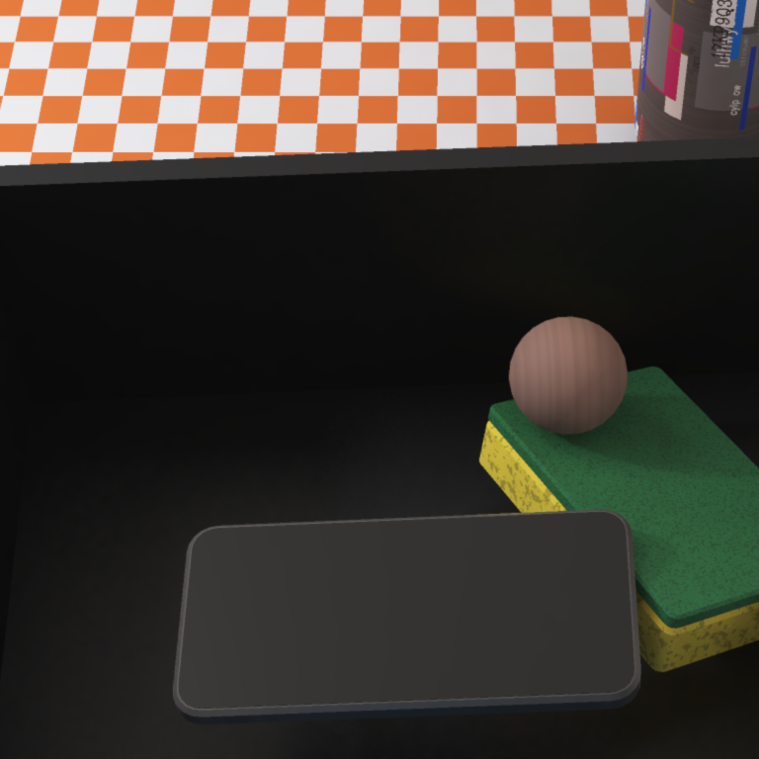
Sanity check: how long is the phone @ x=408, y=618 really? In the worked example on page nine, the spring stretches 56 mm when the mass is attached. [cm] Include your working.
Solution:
Depth ≈ 59.8 cm
Endpoints: (179, 626), (636, 607)
Apparent span = √((636 − 179)² + (626 − 607)²) = 457 px
Focal length ≈ 1930 px
Physical span = depth × apparent span / focal length = 59.8 × 457 / 1930 = 14.2 cm
